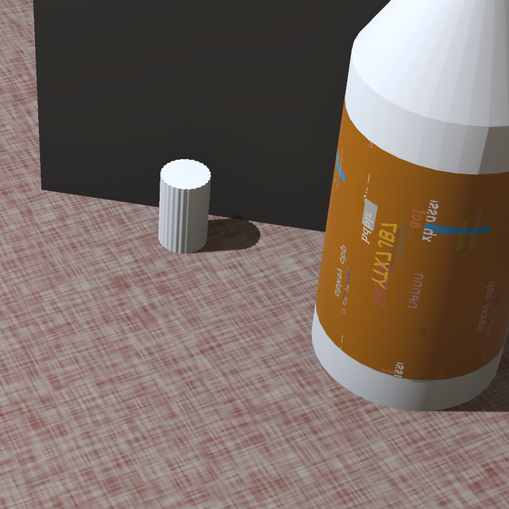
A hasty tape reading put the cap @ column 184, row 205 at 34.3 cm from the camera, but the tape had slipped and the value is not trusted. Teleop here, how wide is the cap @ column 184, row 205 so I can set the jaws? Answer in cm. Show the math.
Distance from the camera ≈ 47.6 cm
Edges: (159, 205), (208, 207)
Size in pixels = √((208 - 159)² + (207 - 205)²) = 49 px
Focal length ≈ 1270 px
True size = distance from the camera × size in pixels / focal length = 47.6 × 49 / 1270 = 1.8 cm
